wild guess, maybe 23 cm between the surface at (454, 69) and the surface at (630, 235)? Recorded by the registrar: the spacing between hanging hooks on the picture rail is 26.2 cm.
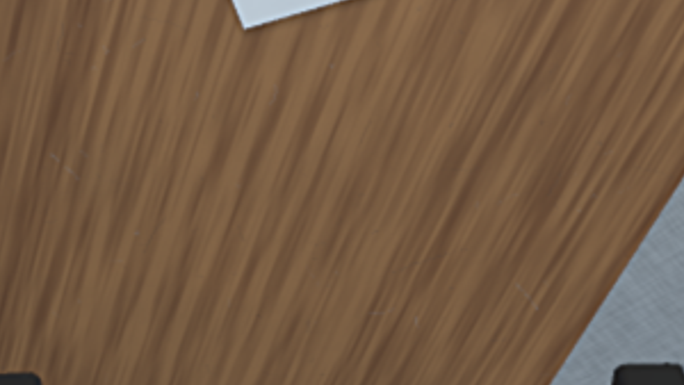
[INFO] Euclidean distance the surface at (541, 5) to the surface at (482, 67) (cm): 3.2
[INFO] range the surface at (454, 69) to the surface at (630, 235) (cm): 11.2
